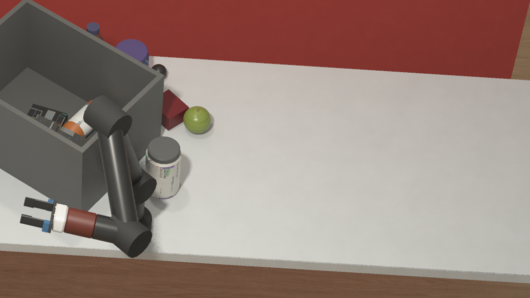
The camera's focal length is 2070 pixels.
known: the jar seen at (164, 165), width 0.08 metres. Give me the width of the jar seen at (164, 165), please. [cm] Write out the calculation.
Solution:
True span: about 8.0 cm (given)
There's nothing to calculate: the width is 8.0 cm.
